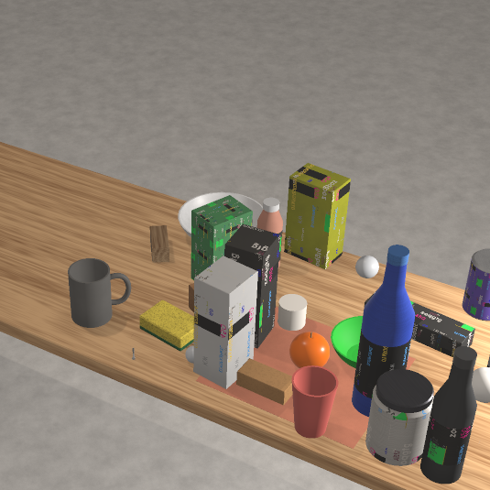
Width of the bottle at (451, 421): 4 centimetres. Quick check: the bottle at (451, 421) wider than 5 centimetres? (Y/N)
N
